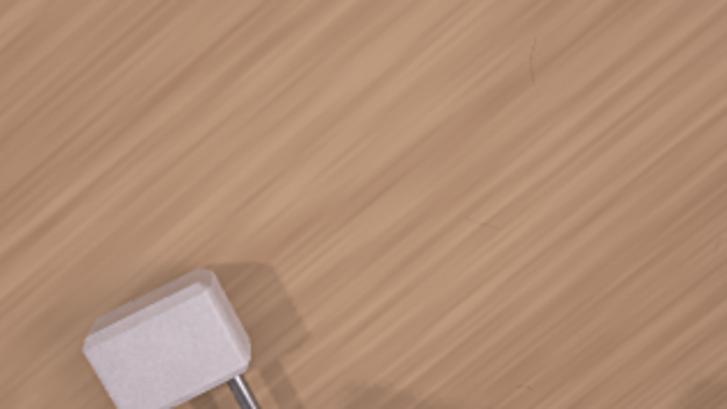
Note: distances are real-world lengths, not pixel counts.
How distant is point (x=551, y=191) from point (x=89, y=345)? 4.6 inches
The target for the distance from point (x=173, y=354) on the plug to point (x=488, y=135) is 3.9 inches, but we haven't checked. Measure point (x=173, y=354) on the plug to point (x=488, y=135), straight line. 3.6 inches
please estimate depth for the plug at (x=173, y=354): 5.9 inches
